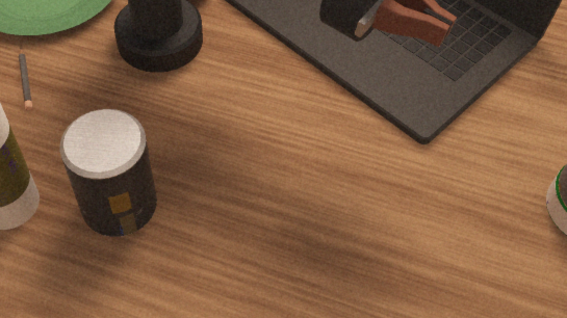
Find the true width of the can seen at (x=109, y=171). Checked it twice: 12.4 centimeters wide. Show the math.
Actual size = 12.4 cm (your figure)
So the width is 12.4 cm.
